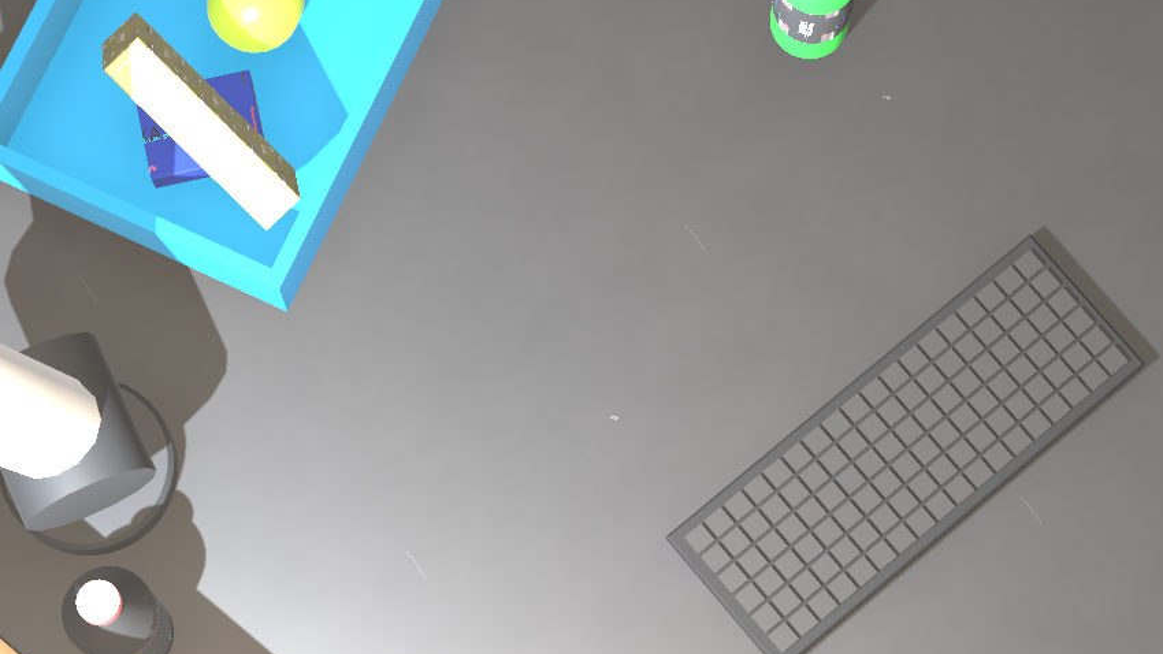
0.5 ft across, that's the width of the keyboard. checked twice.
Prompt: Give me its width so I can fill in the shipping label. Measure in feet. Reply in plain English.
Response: Width-wise, the keyboard comes in at 0.5 ft.

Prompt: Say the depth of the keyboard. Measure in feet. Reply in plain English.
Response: The camera is separated from the keyboard by 10.6 ft.

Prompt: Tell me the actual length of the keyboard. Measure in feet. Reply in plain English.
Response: The overall length of the keyboard works out to 1.4 ft.

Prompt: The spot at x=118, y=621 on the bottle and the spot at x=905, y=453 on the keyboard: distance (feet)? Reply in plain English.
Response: In the real scene, the spot at x=118, y=621 on the bottle and the spot at x=905, y=453 on the keyboard are separated by 2.3 ft, point to point.

